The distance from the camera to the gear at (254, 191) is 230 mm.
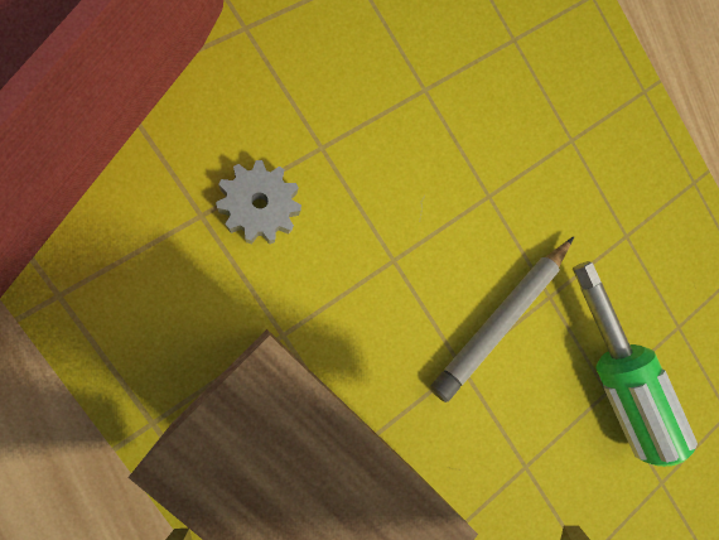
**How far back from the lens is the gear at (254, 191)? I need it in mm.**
230 mm

